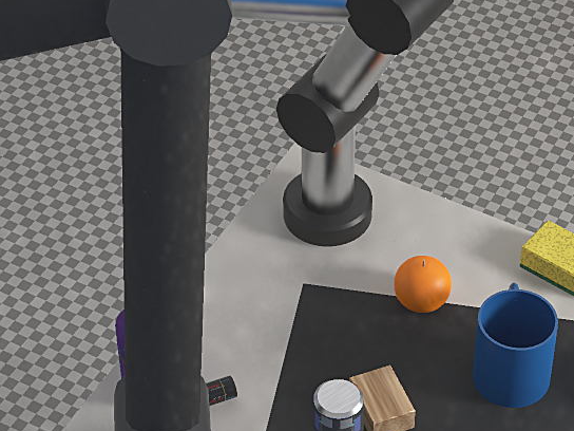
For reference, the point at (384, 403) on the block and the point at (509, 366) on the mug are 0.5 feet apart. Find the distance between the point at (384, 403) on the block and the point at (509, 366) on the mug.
0.5 feet
